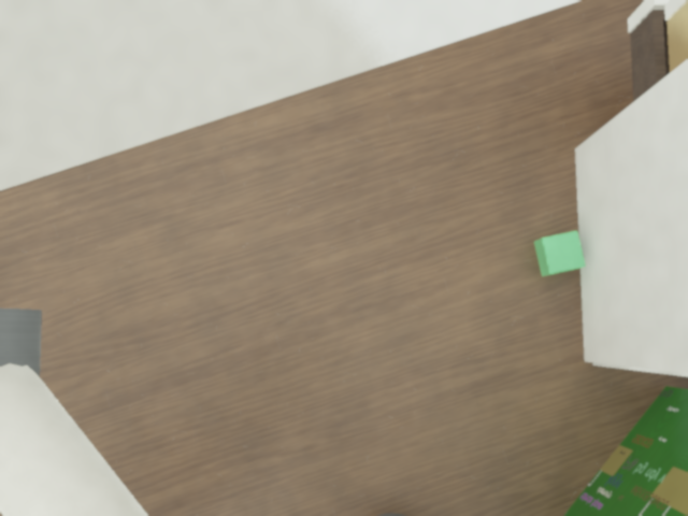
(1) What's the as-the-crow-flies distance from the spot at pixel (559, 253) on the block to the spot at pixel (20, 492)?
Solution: About 54.2 centimeters.
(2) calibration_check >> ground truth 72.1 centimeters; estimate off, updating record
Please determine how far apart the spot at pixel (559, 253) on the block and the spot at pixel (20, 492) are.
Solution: 72.1 centimeters
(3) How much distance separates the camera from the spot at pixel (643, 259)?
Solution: 89.8 centimeters.
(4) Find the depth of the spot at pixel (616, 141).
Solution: Depth: 97.7 centimeters.
